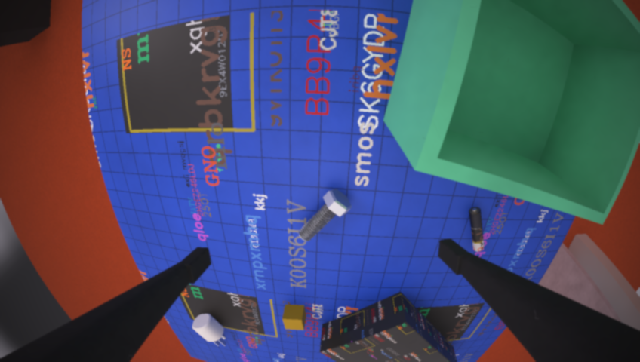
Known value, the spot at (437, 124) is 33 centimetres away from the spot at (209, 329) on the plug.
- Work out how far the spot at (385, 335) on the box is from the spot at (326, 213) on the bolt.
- 14 centimetres
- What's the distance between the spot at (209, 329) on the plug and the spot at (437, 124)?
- 33 centimetres
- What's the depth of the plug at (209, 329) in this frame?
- 27 centimetres
